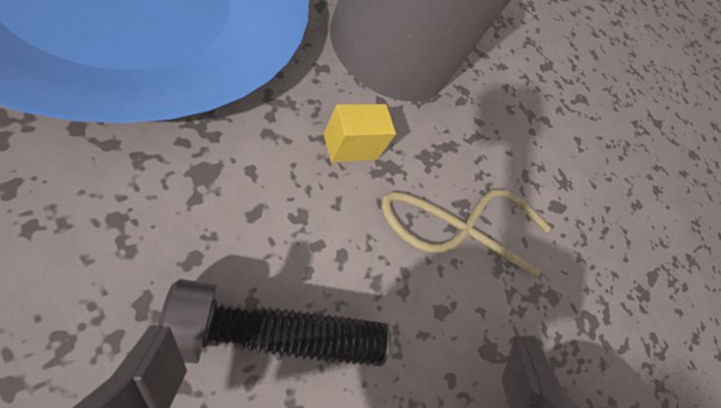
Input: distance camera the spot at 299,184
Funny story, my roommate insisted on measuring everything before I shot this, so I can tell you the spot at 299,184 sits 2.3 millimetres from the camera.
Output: That 2.3 millimetres doesn't fit this picture. I'd estimate 219 millimetres.
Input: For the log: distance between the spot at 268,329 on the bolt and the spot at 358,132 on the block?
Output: 106 millimetres
